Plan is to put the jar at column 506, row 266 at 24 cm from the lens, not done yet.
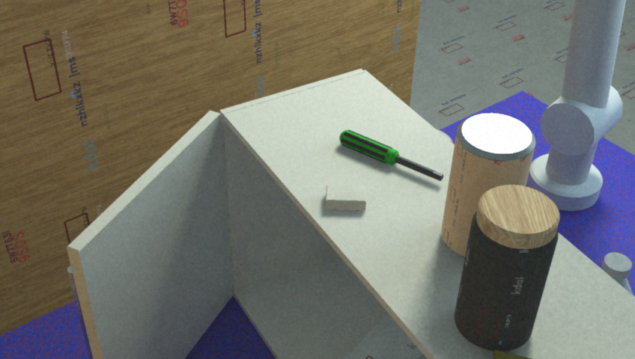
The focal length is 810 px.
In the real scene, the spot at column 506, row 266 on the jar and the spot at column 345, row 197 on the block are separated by 22.7 cm, point to point.
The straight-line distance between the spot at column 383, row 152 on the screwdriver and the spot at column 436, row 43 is 248 cm.
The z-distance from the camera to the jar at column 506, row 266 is 59 cm.
